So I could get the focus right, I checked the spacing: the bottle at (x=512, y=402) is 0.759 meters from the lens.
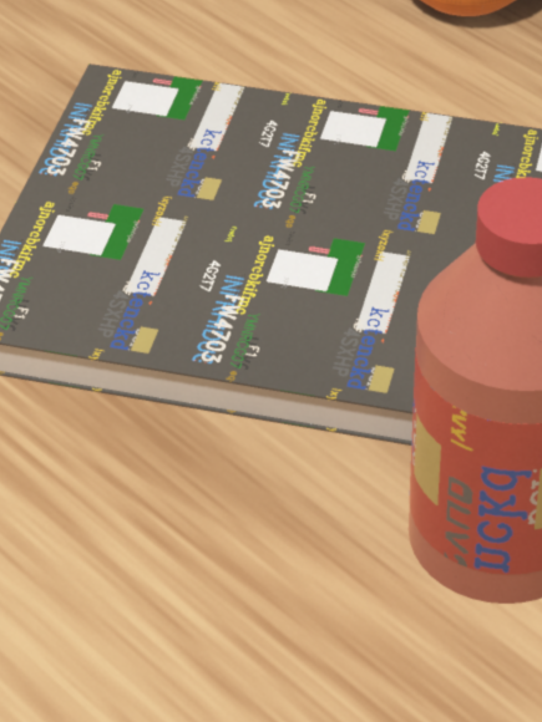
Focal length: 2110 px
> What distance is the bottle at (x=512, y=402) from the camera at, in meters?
0.759 meters
